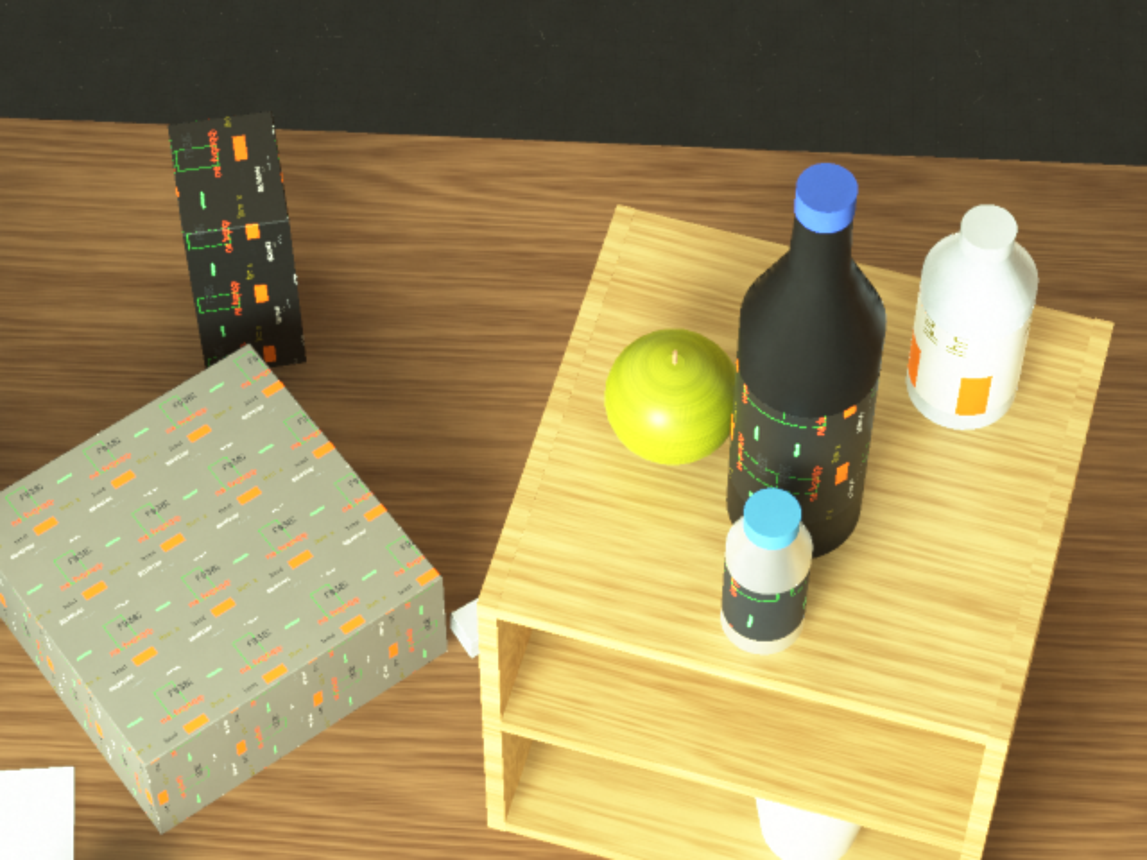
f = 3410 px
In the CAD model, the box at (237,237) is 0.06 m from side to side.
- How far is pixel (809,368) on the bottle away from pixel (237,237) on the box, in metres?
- 0.5 m.
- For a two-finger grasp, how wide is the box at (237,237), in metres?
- 0.06 m.
